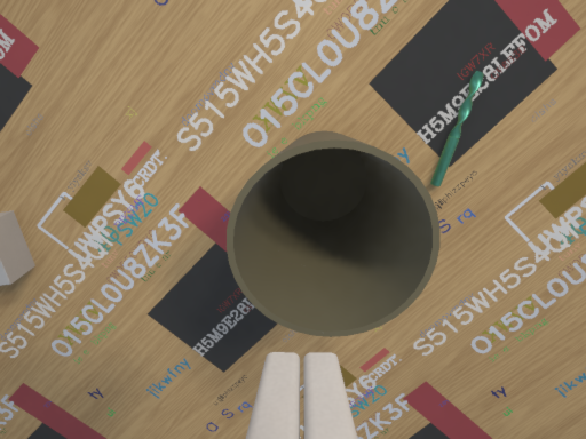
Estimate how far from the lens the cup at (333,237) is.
about 27 cm
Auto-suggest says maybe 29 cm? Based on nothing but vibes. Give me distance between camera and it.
about 27 cm
